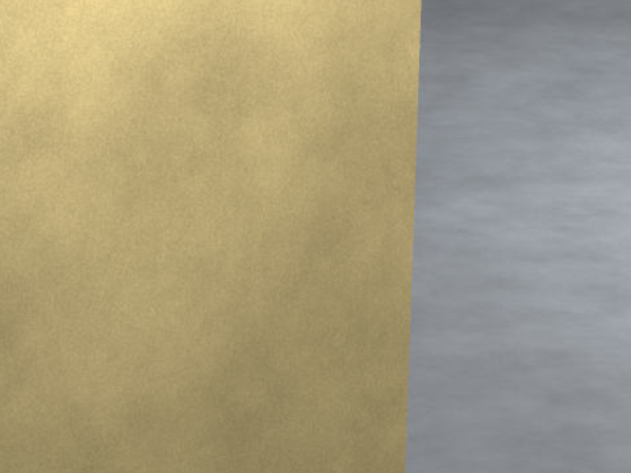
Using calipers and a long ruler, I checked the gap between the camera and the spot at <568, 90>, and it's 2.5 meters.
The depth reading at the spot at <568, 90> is 2.5 meters.
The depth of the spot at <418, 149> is 2.3 meters.
